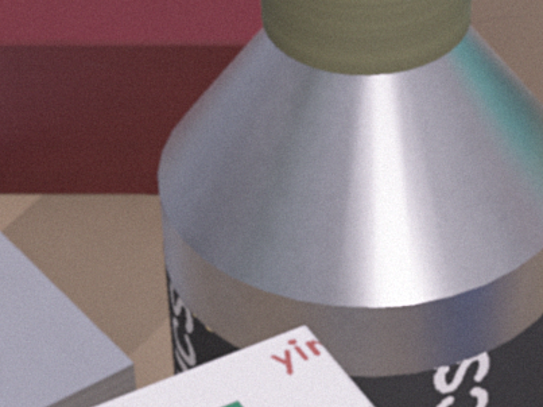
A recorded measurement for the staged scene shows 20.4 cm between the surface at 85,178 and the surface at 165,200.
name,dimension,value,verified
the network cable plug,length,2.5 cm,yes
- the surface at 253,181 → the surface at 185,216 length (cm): 1.9
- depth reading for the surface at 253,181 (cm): 45.8
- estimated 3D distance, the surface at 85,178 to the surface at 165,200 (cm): 20.4
